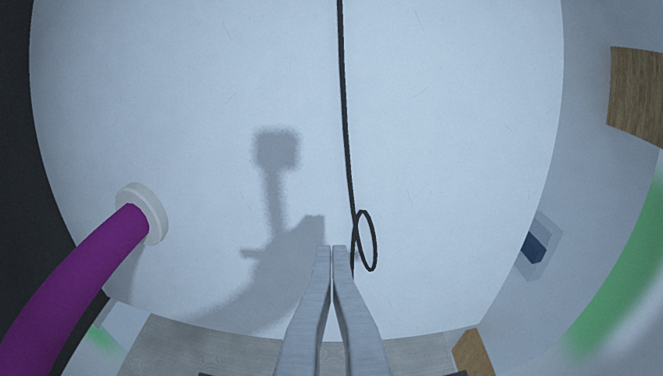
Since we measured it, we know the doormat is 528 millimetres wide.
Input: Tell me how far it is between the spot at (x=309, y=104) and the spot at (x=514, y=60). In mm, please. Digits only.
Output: 220
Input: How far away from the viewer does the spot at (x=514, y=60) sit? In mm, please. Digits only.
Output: 173
